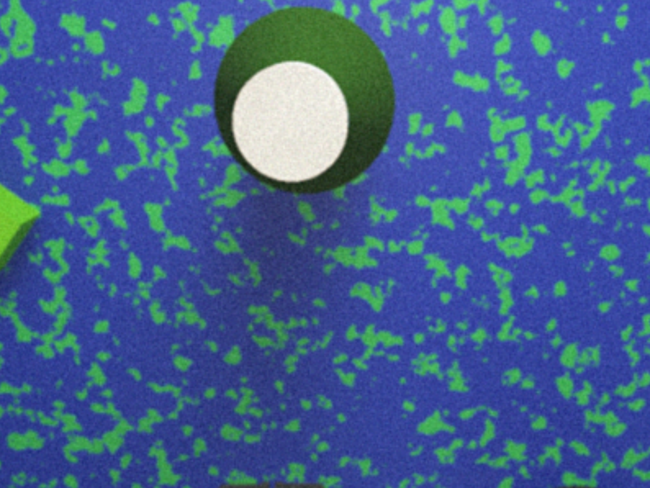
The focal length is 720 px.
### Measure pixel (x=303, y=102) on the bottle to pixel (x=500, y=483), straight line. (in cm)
32.9

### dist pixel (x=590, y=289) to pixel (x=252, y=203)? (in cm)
19.3

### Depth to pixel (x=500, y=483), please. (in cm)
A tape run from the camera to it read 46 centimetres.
46

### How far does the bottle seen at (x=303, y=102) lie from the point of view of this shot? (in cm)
20

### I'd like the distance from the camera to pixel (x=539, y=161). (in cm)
40.3

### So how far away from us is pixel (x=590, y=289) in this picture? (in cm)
42.2

